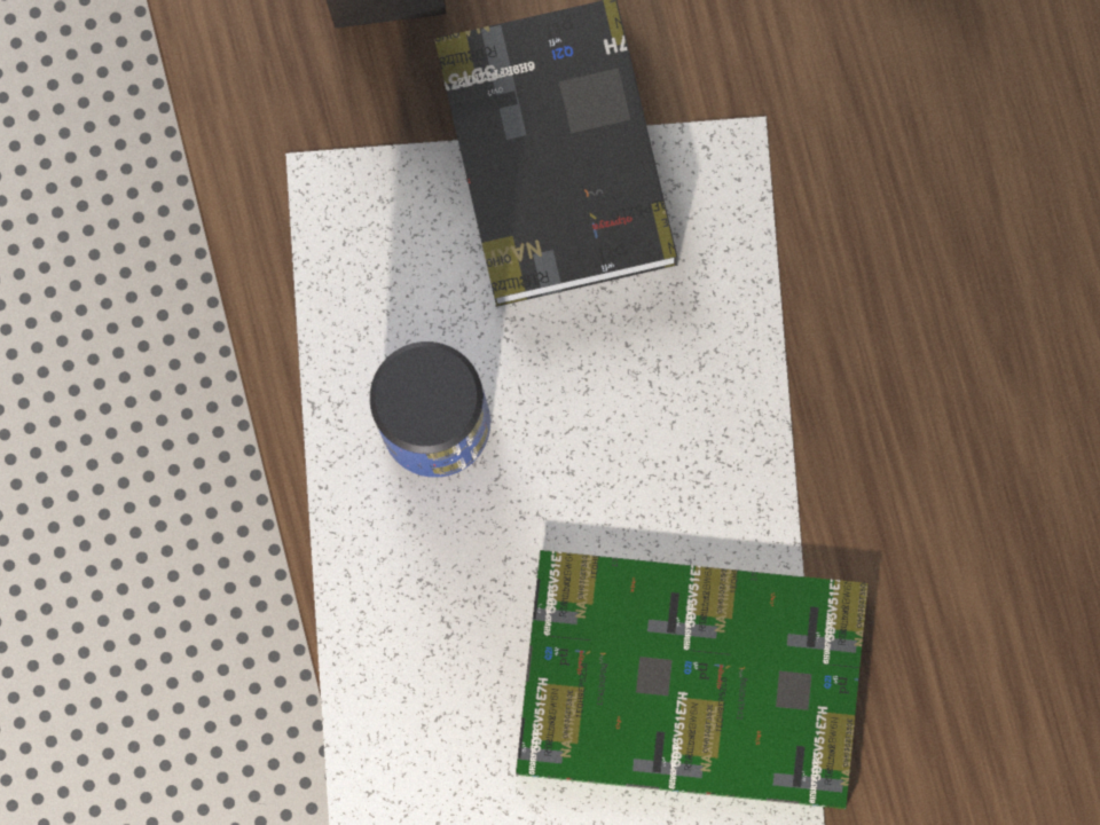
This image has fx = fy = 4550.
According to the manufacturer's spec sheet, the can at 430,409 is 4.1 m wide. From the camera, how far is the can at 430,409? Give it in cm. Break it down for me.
4.1 m can't be right, so I'll go by the picture.
Physical size ≈ 7.2 cm
Opposite edges: (377, 427), (482, 392)
Apparent size = √((482 − 377)² + (427 − 392)²) = 111 px
Distance from the camera = focal length × physical size ÷ apparent size = 4550 × 7.2 ÷ 111 = 295.1 cm
